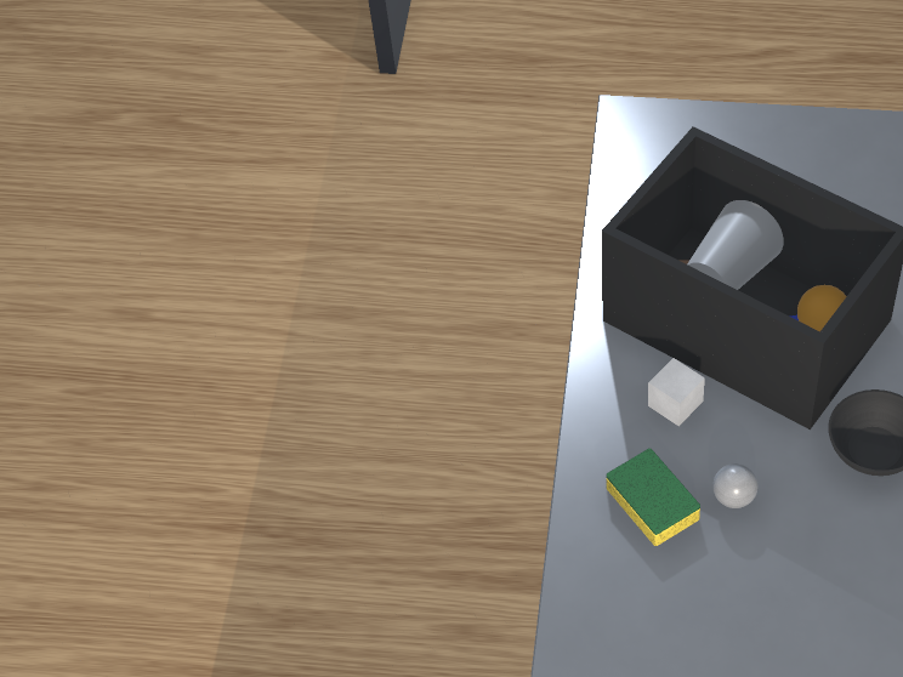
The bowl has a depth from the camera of 2.11 m.
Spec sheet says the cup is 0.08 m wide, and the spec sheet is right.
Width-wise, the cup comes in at 0.08 m.
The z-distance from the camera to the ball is 1.99 m.
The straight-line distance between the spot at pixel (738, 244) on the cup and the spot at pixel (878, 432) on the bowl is 0.28 m.
